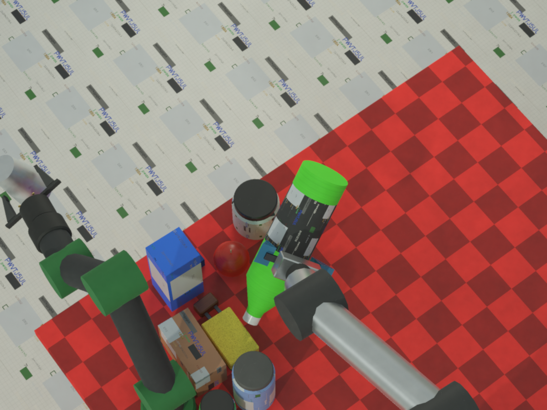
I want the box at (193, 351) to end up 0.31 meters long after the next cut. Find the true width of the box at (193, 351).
0.07 meters
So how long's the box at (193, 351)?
0.15 meters
